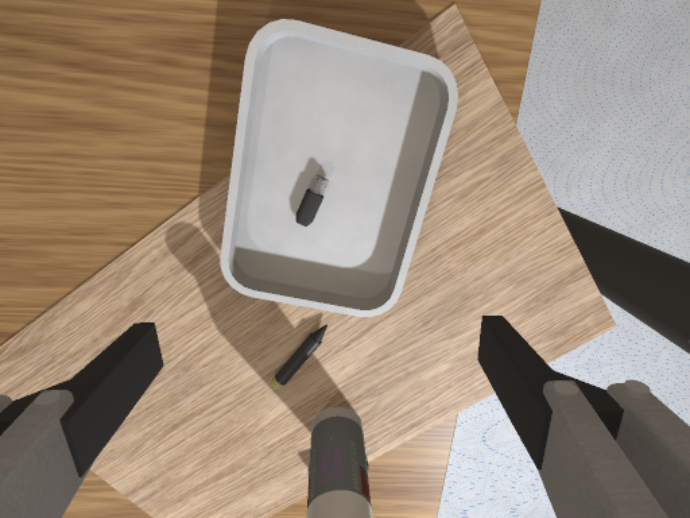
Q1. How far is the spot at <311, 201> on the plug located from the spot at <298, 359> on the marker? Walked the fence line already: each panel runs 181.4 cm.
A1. roughly 16.7 cm

